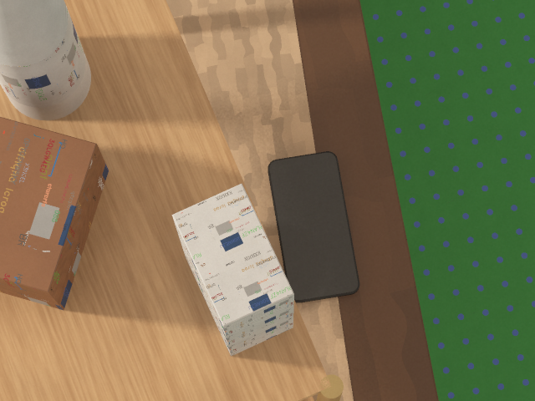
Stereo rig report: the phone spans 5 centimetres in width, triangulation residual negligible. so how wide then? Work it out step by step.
Actual span ≈ 5.0 cm (given)
There's nothing to calculate: the width is 5.0 cm.
